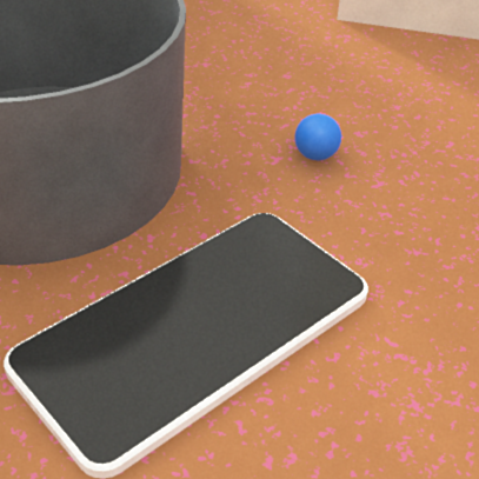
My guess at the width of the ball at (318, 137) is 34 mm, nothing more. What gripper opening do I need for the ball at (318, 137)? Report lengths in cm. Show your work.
Distance from the camera ≈ 45.4 cm
Edge pixels: (294, 137), (340, 137)
Apparent size = 340 - 294 = 46 px
Focal length ≈ 810 px
Actual size = distance from the camera · apparent size / focal length = 45.4 · 46 / 810 = 2.6 cm
